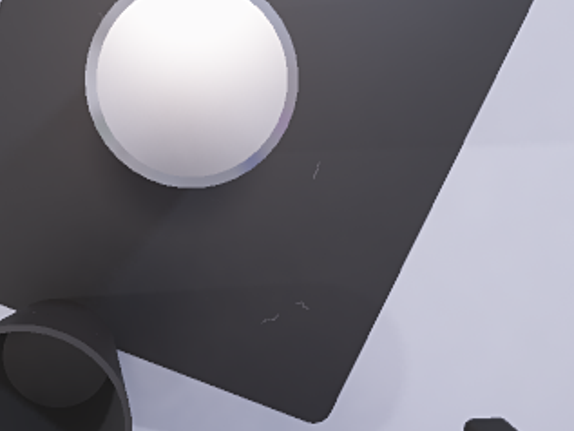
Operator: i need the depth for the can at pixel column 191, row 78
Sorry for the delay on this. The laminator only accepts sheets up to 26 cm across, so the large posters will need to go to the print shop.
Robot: 19 cm
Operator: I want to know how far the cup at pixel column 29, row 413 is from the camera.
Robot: 31 cm
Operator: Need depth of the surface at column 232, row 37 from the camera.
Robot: 19 cm
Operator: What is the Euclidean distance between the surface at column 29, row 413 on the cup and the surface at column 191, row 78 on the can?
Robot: 22 cm
